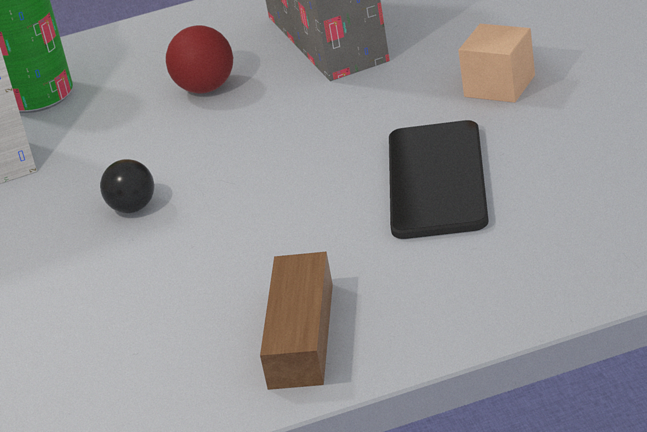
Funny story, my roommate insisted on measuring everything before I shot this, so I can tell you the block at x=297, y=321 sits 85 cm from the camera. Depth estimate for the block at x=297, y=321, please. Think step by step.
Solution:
Distance ~ 85.0 cm, as given
There's nothing to calculate: the depth is 85.0 cm.
